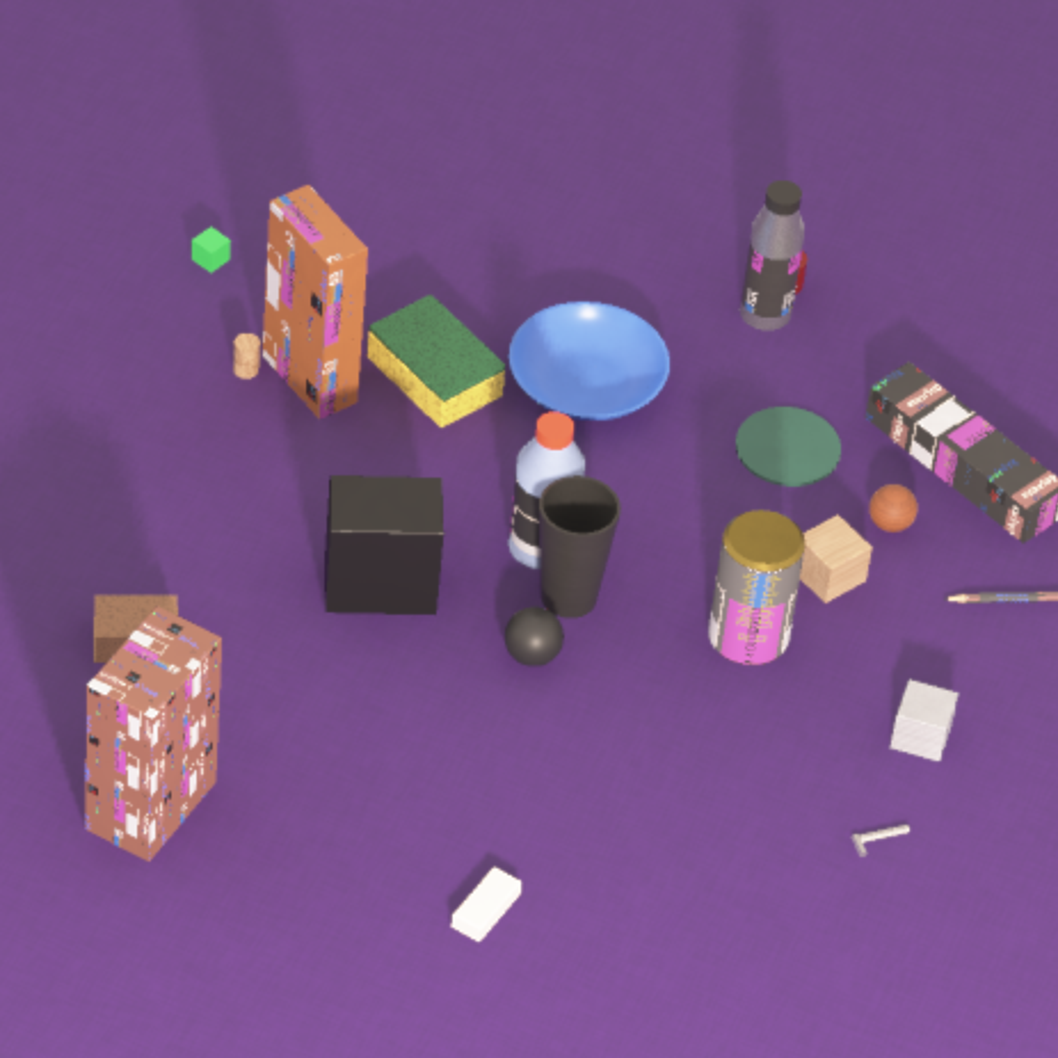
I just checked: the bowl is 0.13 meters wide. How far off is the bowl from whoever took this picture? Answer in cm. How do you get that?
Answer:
True span = 13.0 cm (as stated)
Edge pixels: (510, 361), (668, 361)
Span in pixels = 668 - 510 = 158 px
Focal length ≈ 5060 px
Depth = focal length * true span / span in pixels = 5060 * 13.0 / 158 = 416.3 cm
